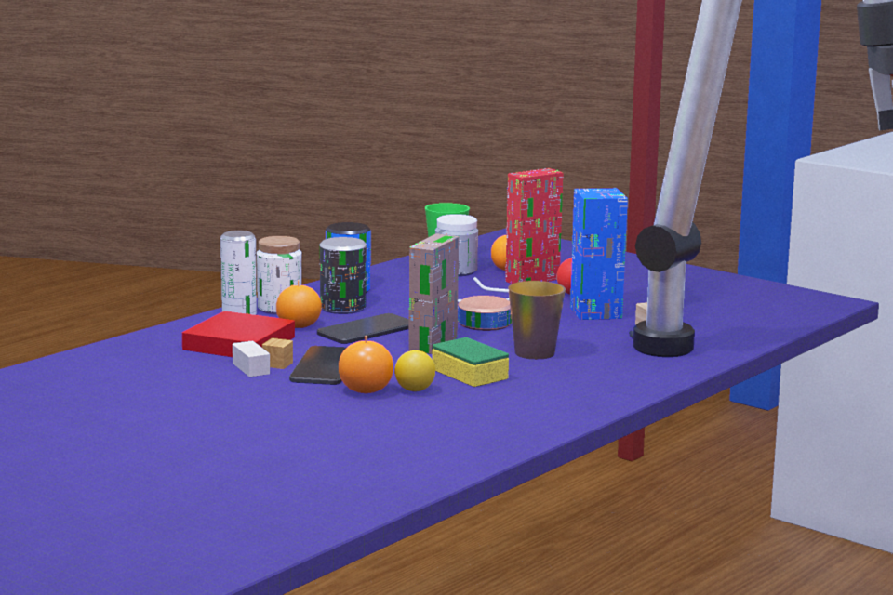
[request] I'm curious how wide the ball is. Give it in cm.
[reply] 5 centimeters
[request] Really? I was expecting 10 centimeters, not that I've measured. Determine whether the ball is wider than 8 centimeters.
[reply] no
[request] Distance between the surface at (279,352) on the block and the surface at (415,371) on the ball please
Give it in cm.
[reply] 23 centimeters
